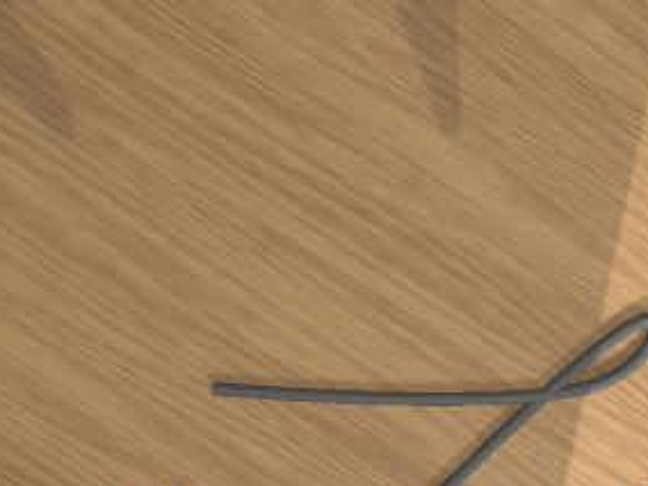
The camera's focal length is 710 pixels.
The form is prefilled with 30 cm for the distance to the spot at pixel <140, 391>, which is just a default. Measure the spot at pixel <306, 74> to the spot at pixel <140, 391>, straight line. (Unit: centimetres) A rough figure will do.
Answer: About 12 cm.
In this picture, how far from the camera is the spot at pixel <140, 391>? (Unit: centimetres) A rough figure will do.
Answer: About 24 cm.
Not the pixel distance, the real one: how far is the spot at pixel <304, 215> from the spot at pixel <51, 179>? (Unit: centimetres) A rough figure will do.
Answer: About 8 cm.
